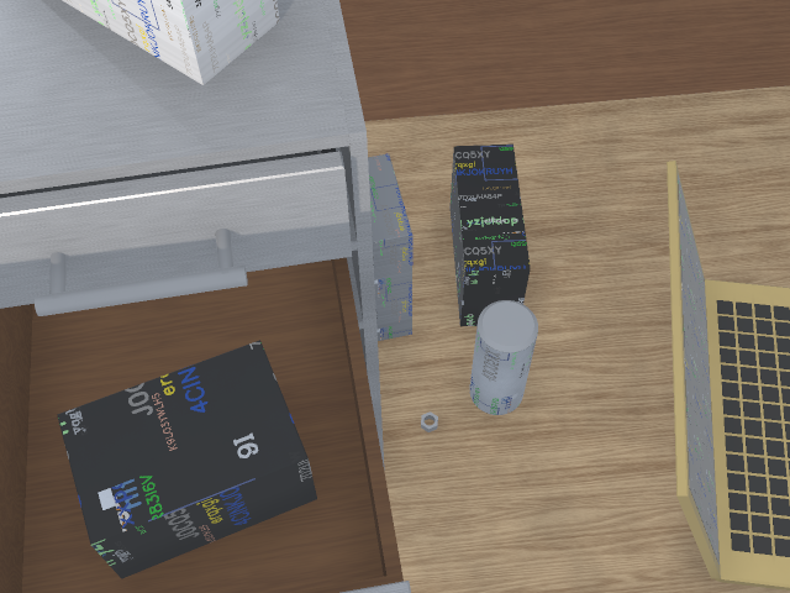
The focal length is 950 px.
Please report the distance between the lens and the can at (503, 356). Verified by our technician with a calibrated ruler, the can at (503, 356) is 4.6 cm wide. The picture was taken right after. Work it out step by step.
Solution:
Physical span ≈ 4.6 cm, as given
Endpoints: (474, 354), (530, 361)
Span in pixels = √((530 - 474)² + (361 - 354)²) = 56 px
Depth = focal length · physical span / span in pixels = 950 · 4.6 / 56 = 78.0 cm
